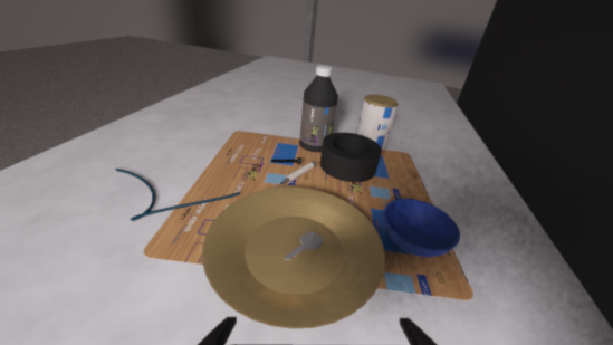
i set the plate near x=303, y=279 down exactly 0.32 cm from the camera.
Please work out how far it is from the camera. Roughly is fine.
0.32 cm can't be right. It looks like about 0.32 meters.
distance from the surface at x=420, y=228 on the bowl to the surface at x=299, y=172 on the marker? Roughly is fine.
Just about 0.22 meters.
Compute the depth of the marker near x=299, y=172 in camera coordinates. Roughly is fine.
Depth: 0.5 meters.
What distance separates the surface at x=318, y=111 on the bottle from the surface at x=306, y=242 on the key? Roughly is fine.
approx 0.28 meters
